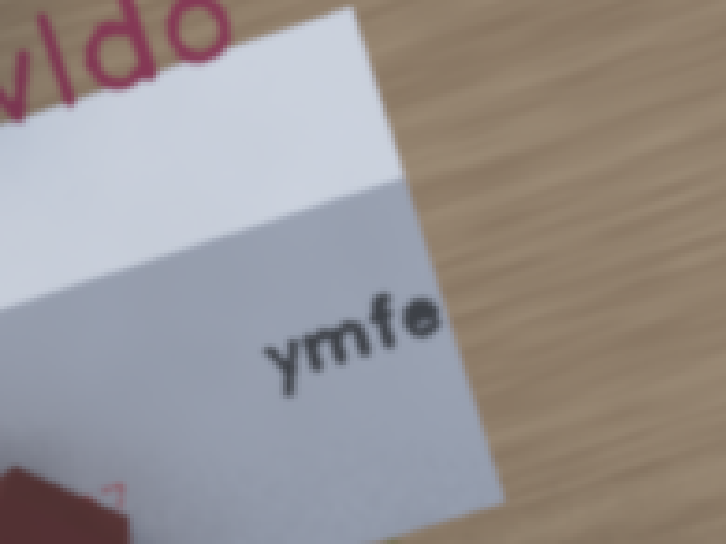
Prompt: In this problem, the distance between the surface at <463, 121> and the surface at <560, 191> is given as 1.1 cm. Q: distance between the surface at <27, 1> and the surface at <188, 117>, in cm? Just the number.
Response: 1.8

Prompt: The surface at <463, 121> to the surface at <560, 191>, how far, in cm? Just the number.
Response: 1.1

